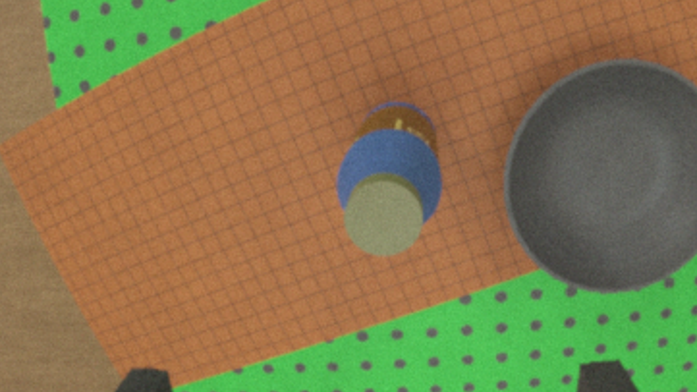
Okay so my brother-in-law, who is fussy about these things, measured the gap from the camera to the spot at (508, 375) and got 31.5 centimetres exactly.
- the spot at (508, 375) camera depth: 31.5 centimetres
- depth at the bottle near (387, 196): 17.7 centimetres
